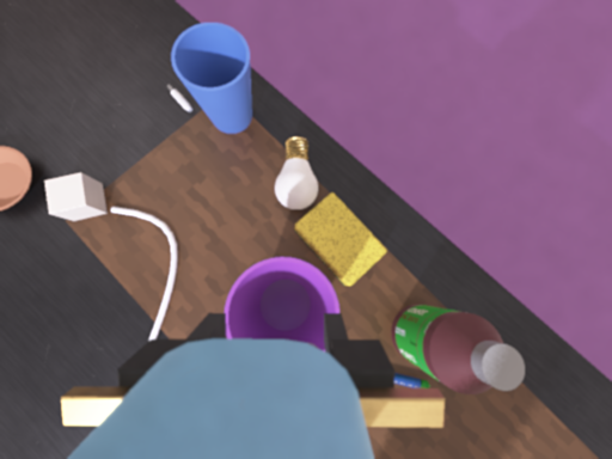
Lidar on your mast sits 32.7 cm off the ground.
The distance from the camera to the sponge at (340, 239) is 32.5 cm.
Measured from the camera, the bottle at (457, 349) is 22.8 cm away.
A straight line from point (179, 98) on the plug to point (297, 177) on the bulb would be 18.8 cm long.
